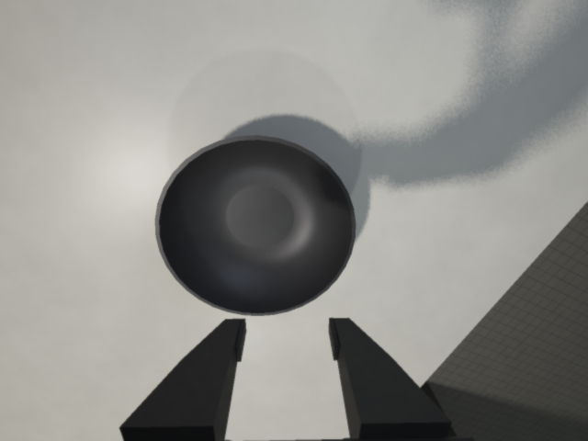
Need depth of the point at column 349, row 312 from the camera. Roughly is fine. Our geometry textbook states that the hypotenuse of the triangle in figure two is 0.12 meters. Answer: Roughly 0.31 meters
